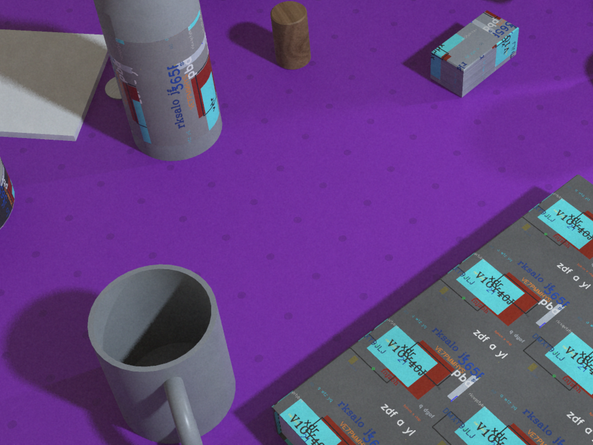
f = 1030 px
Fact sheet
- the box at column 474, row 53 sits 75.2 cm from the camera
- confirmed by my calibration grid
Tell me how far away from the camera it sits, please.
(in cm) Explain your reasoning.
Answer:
Depth = 75.2 cm (your figure)
No estimate is needed, so the answer is 75.2 cm.
